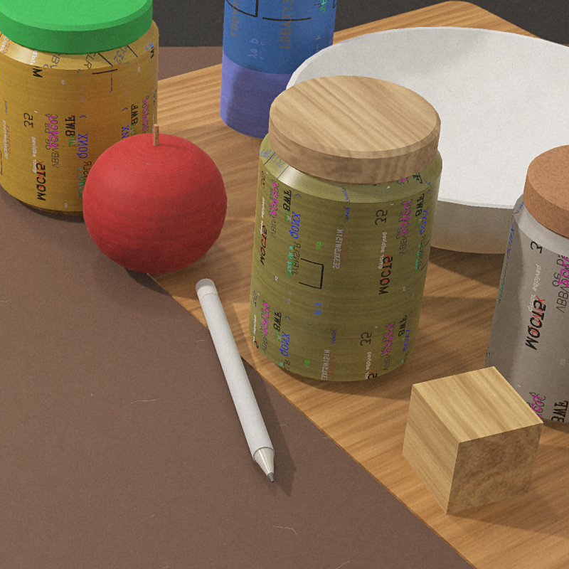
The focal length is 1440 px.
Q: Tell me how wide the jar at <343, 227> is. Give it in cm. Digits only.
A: 7
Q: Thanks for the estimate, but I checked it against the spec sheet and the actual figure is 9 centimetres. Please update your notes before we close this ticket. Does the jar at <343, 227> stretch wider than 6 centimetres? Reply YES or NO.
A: YES
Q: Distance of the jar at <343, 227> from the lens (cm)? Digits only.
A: 70
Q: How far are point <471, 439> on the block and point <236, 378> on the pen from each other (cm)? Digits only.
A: 14
